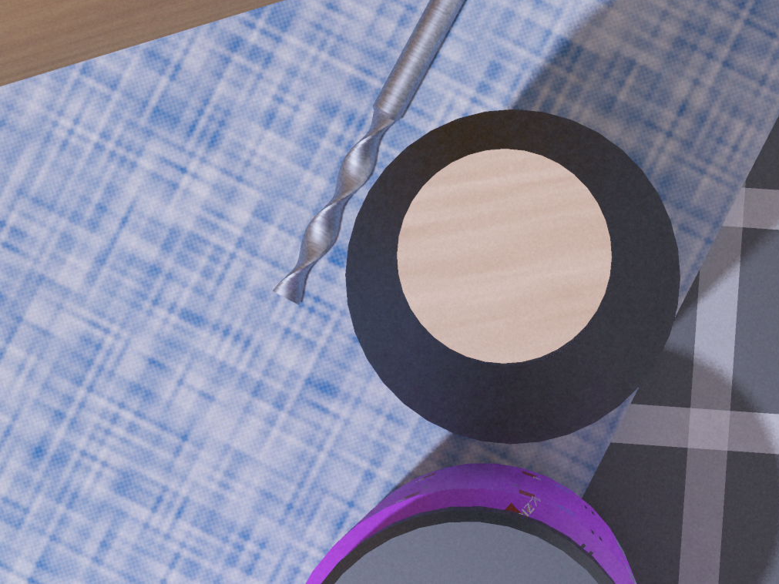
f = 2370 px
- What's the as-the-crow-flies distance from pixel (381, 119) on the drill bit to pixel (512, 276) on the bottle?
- I'd say 23.2 centimetres.
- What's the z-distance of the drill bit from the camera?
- The depth is 55.8 centimetres.
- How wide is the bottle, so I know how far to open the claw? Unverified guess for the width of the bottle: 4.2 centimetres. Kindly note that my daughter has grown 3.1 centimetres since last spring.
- Somewhere near 5.9 centimetres.
